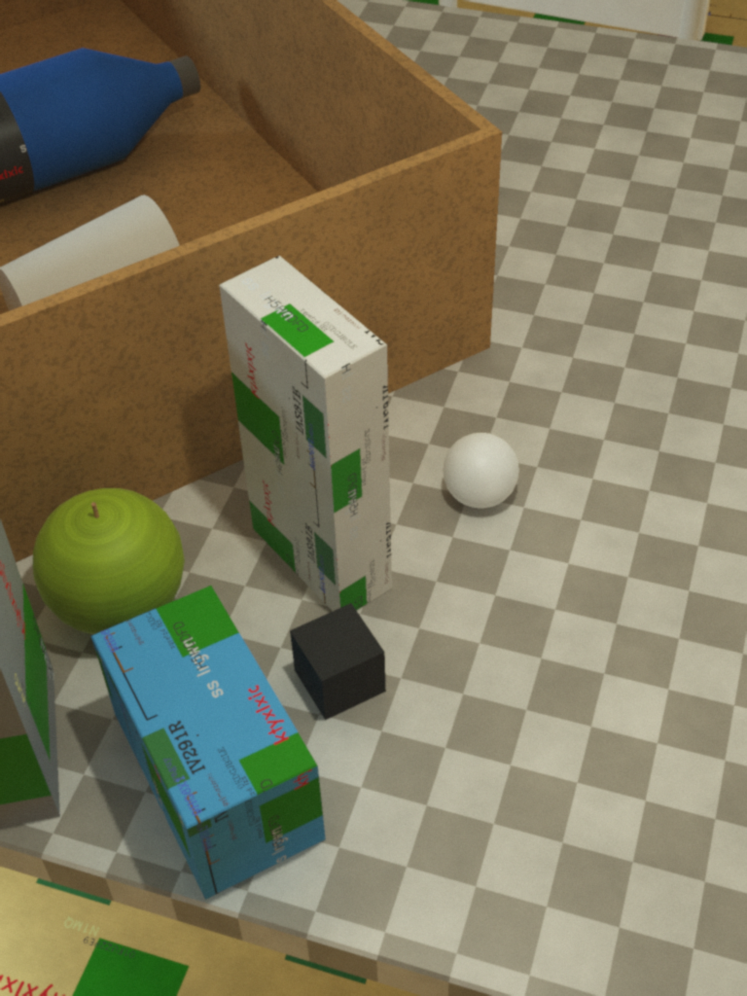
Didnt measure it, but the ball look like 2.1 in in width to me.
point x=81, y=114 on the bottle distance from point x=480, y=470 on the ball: 17.4 in
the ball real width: 1.7 in
